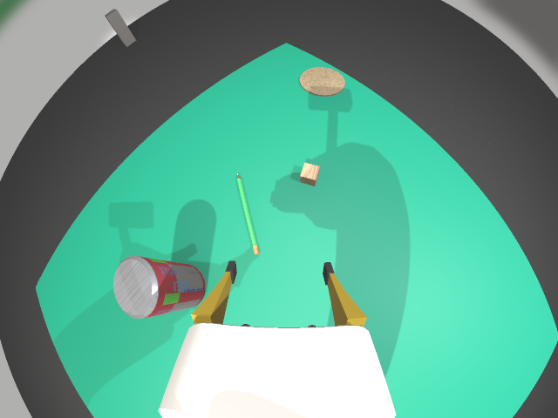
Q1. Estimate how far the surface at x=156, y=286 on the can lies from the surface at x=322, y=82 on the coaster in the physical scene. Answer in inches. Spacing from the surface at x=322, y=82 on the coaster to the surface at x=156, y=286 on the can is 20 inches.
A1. 20 inches

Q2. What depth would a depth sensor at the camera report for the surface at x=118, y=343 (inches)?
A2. 12.8 inches

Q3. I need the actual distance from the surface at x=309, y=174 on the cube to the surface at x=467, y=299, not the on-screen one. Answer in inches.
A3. 15.3 inches

